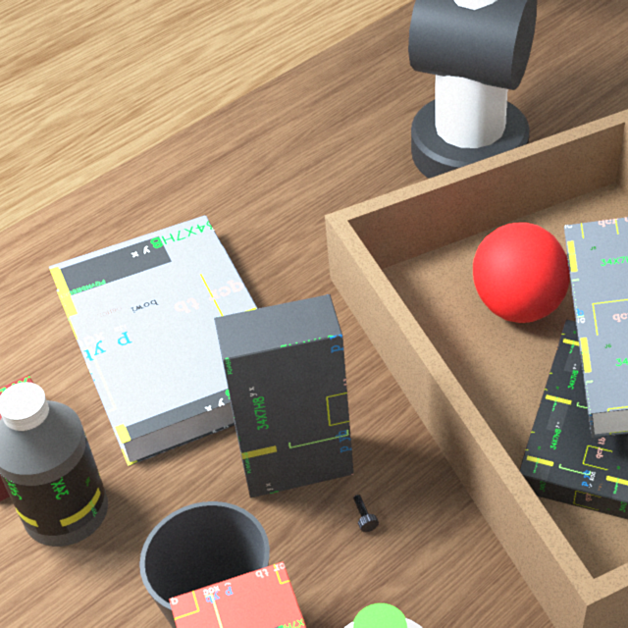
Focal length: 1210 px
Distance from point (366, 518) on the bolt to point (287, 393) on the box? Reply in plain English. approx 11.7 centimetres
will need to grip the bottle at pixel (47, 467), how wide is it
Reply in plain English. roughly 6 centimetres
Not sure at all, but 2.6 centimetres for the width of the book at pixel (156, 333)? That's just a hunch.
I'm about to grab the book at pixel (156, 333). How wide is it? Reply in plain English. Roughly 14 centimetres.
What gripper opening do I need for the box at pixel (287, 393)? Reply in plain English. 7.9 centimetres wide.
